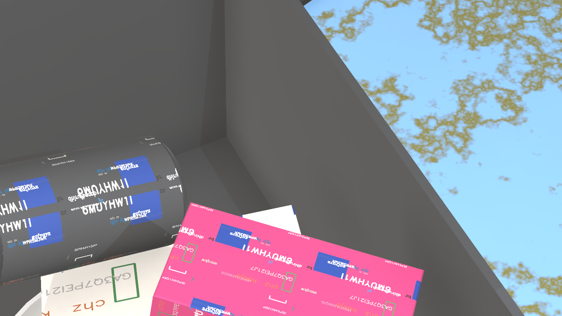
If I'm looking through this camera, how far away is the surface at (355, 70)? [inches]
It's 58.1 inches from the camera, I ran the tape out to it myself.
58.1 inches from the camera.
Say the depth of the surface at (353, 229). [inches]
47.2 inches.
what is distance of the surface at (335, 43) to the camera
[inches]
That's 58.9 inches.
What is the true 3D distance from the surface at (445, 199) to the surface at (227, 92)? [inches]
8.1 inches
